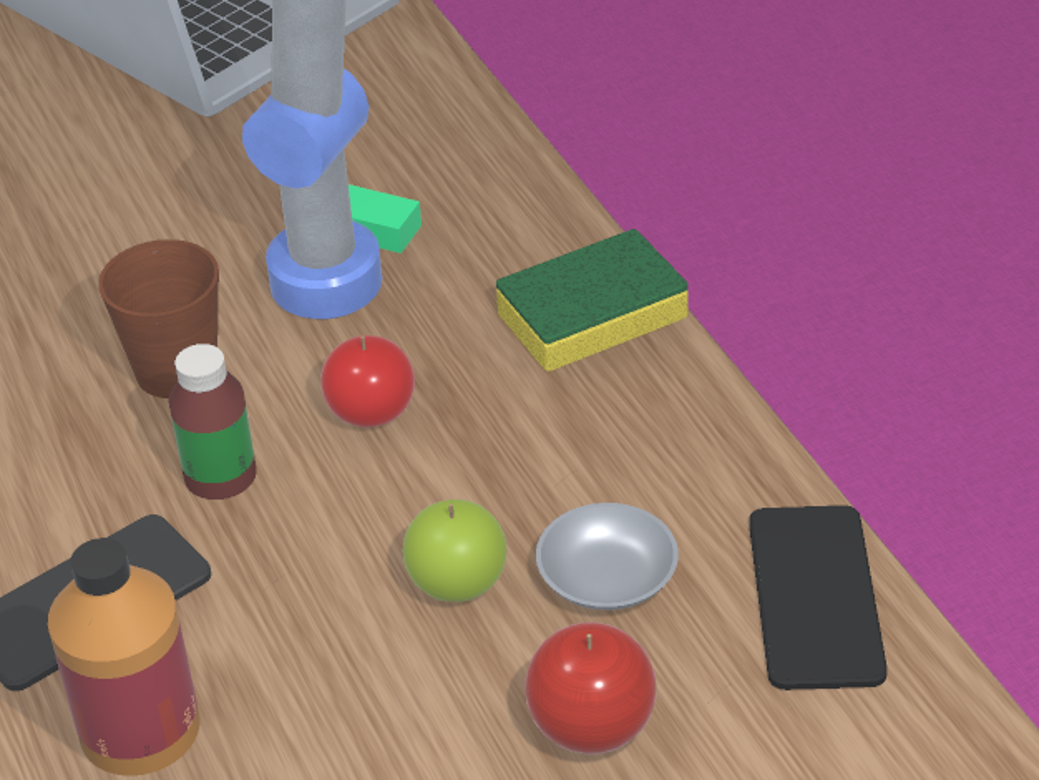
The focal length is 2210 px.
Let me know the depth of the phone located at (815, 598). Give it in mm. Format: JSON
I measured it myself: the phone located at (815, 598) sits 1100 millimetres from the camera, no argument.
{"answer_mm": 1100}
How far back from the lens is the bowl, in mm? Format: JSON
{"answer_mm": 1132}
